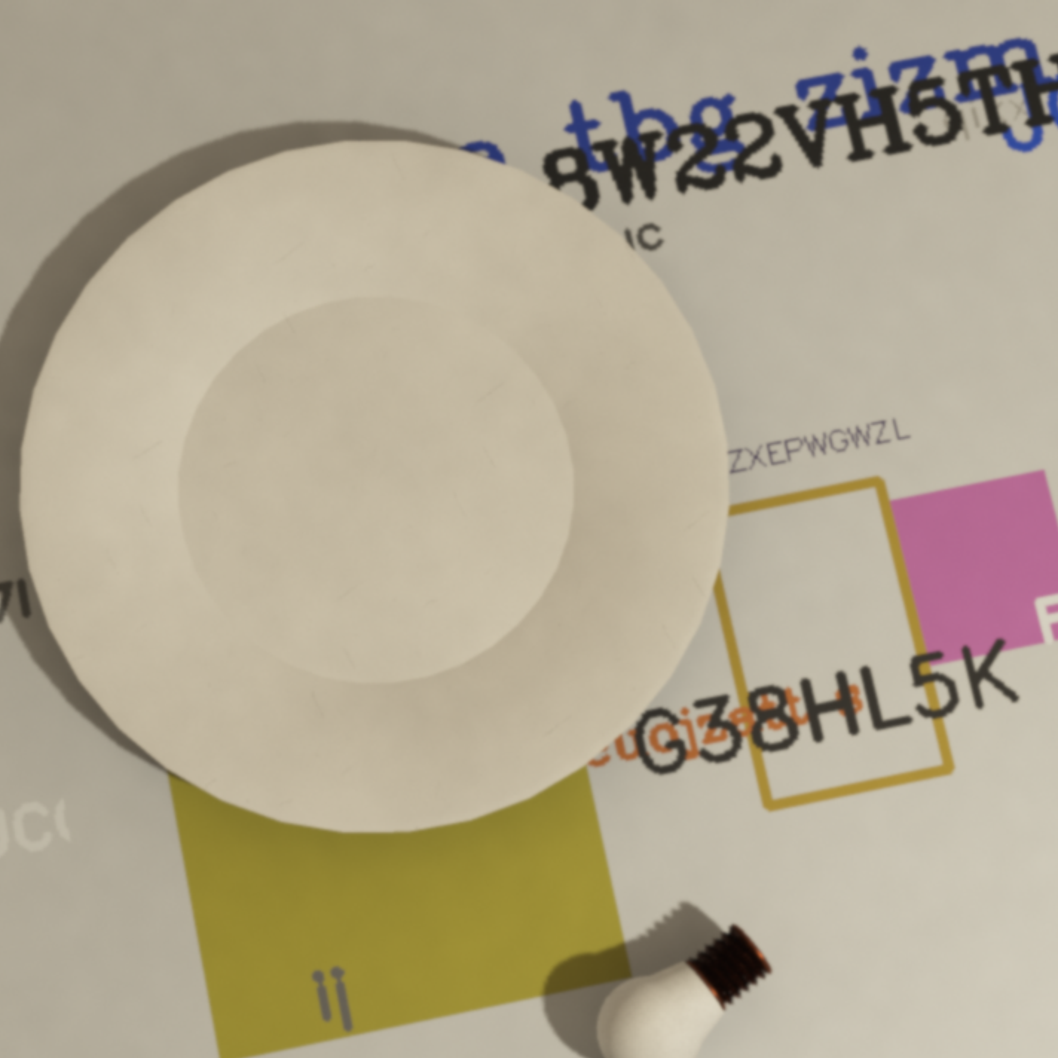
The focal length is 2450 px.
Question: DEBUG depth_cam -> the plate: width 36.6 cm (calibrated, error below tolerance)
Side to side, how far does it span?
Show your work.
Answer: Physical size ≈ 36.6 cm (given)
No estimate is needed, so the answer is 36.6 cm.
